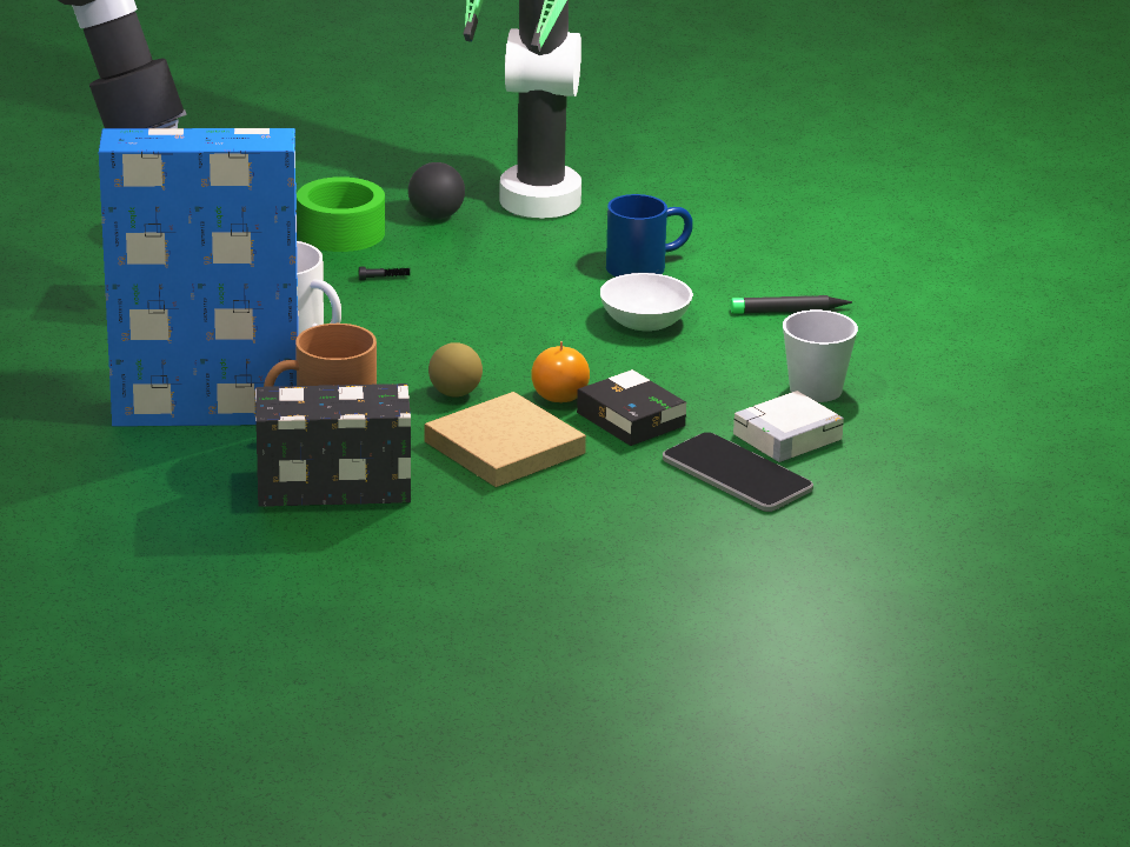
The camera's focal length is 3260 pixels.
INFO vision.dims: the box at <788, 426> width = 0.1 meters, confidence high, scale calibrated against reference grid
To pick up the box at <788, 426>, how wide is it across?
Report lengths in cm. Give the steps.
Actual span ≈ 10.0 cm (your figure)
Answer: 10.0 cm
